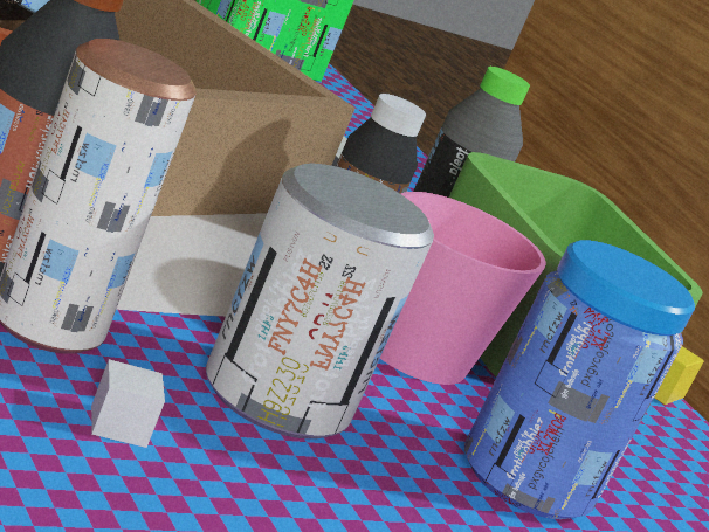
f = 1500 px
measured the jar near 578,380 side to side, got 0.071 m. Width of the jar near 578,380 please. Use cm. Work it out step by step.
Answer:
Real size ≈ 7.1 cm (given)
So the width is 7.1 cm.
